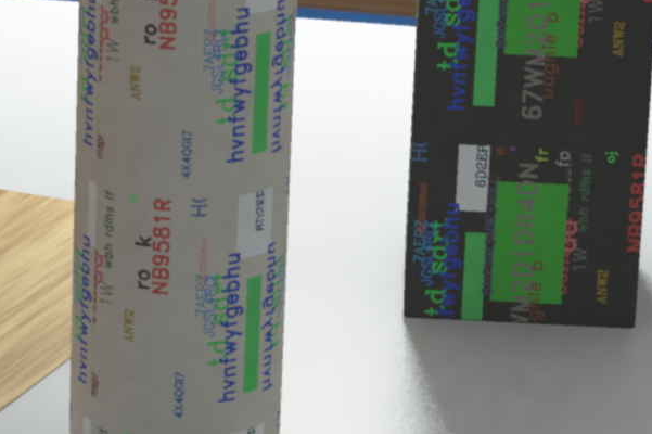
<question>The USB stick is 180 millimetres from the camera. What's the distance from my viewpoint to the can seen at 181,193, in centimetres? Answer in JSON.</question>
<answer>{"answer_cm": 93.2}</answer>
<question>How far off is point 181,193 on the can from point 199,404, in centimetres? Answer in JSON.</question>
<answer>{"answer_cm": 5.4}</answer>
